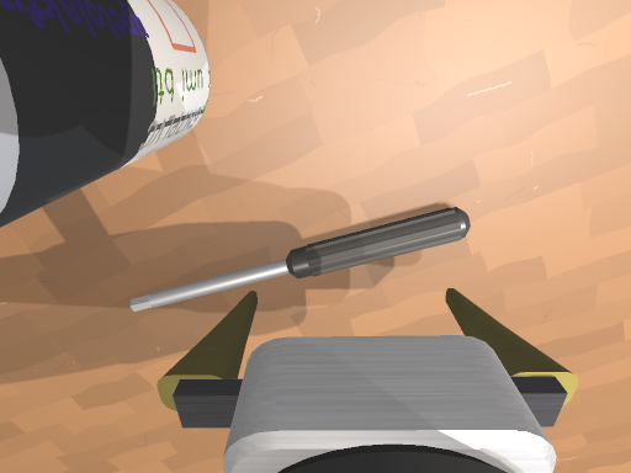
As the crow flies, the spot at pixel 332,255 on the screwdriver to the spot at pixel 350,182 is 31 mm.
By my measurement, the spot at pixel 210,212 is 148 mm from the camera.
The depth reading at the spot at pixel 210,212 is 148 mm.
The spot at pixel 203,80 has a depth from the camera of 114 mm.
